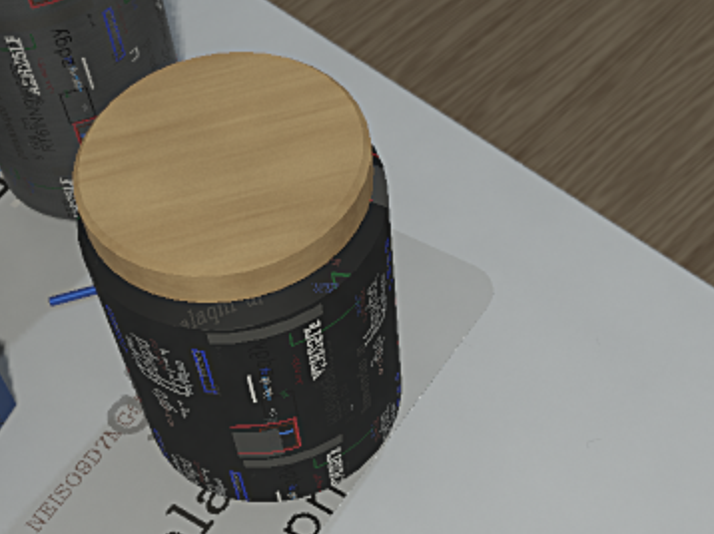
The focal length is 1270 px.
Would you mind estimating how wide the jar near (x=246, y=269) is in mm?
83mm

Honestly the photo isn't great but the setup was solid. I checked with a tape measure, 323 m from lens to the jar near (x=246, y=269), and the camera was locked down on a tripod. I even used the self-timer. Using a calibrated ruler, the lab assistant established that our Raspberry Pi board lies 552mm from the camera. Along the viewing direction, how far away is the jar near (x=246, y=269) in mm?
323 m can't be right. It looks like about 323mm.

